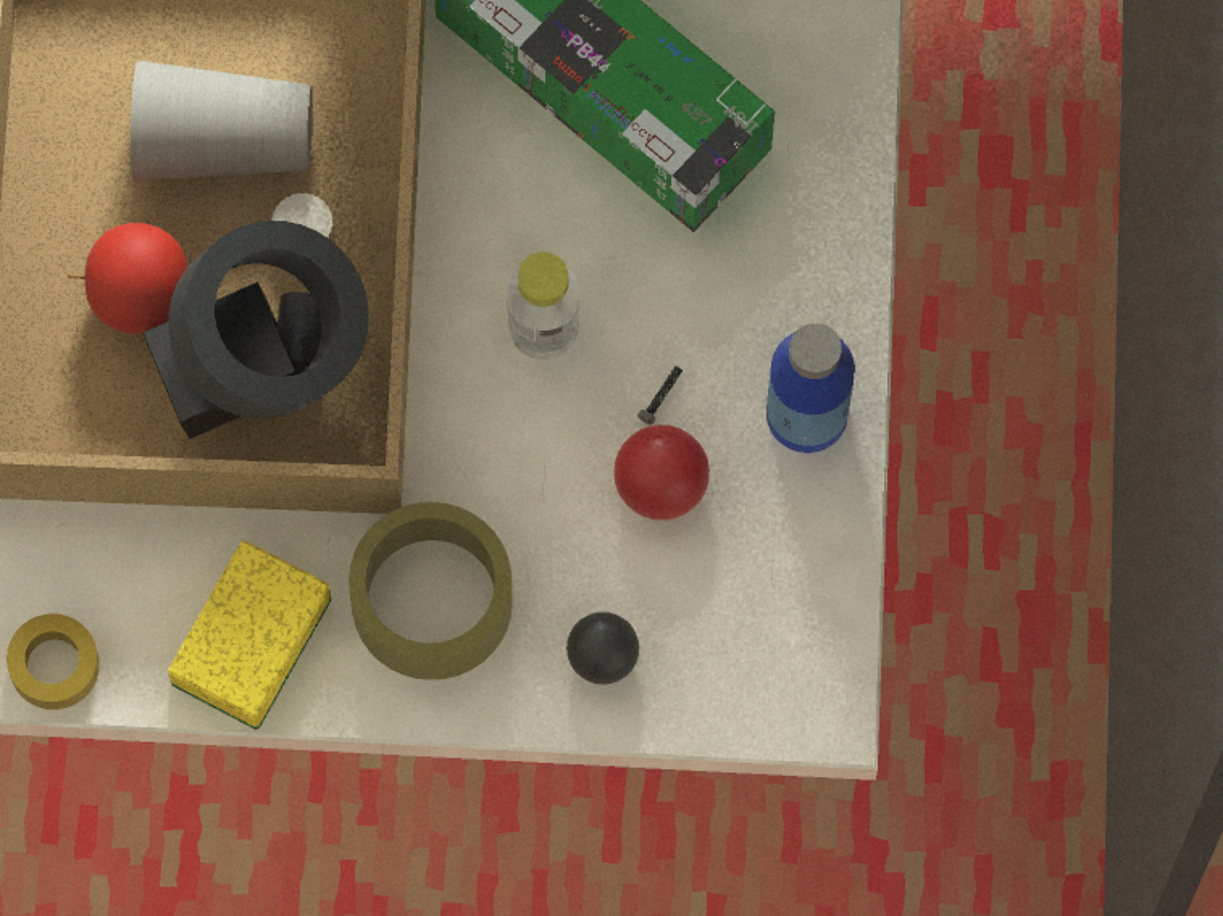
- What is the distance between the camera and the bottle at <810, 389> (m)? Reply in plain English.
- Roughly 3.57 m.
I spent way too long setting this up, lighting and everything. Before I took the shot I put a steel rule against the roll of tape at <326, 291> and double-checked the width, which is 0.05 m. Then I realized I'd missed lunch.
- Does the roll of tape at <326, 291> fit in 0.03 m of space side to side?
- nope
